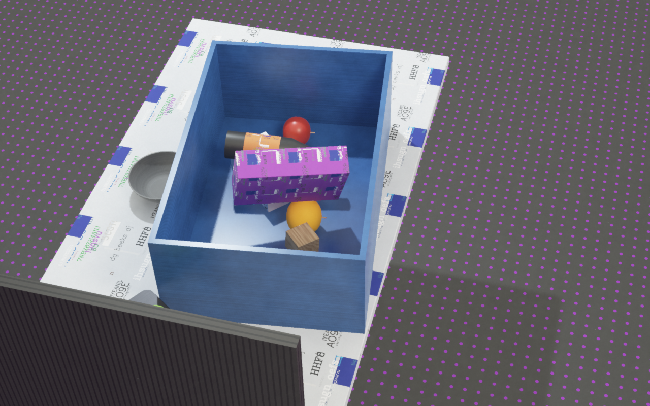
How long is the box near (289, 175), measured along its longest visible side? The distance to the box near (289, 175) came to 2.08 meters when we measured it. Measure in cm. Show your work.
Distance from the camera = 208.0 cm, as given
Edges: (231, 178), (349, 171)
Size in the image = √((349 - 231)² + (178 - 171)²) = 118 px
Focal length ≈ 1070 px
Physical size = distance from the camera · size in the image / focal length = 208.0 · 118 / 1070 = 22.9 cm
